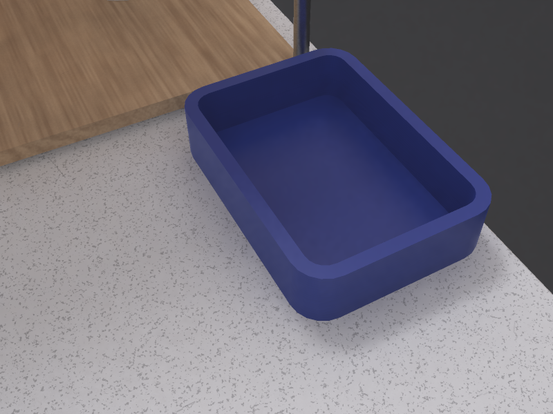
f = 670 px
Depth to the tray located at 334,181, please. Roughly 35.3 cm
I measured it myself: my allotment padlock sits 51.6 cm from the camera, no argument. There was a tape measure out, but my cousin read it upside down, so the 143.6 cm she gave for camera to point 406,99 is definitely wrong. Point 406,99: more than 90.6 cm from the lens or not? Yes
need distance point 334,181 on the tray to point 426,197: Roughly 4.8 cm
